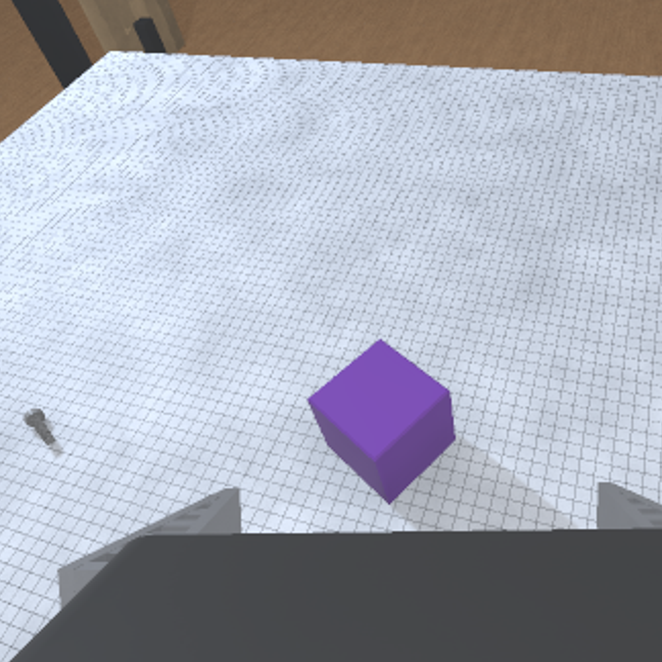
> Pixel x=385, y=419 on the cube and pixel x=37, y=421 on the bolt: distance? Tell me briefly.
It comes to 0.238 m.
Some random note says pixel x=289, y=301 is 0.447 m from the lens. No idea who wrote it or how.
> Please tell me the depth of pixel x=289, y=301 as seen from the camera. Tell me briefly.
About 0.445 m from the camera.
